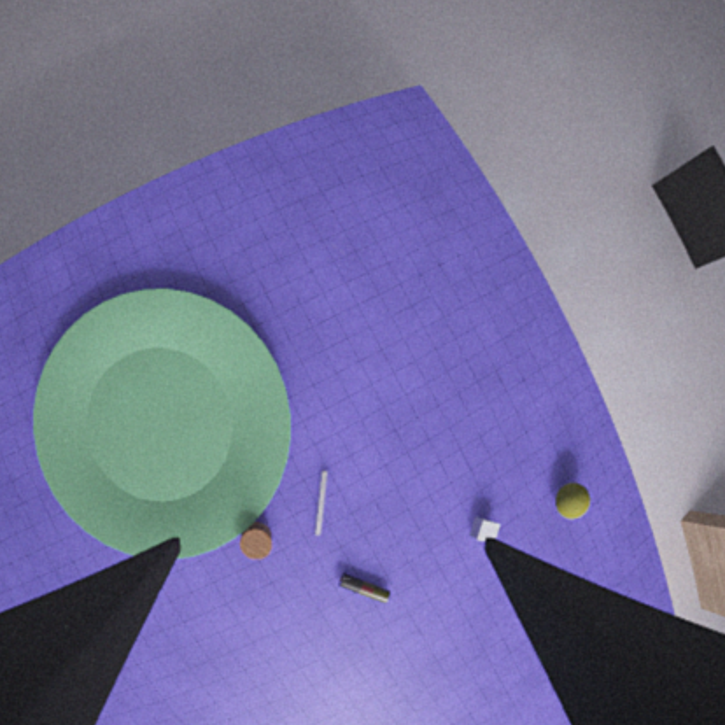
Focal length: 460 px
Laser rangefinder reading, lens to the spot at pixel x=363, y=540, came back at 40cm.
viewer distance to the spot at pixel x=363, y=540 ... 40cm
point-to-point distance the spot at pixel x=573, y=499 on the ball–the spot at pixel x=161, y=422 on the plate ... 40cm
